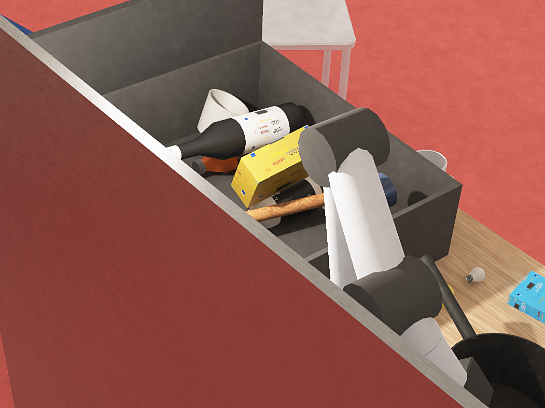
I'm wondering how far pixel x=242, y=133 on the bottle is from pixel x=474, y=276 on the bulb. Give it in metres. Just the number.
0.516
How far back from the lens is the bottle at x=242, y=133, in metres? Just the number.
1.927
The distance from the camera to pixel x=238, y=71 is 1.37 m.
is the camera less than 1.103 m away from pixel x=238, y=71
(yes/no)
no
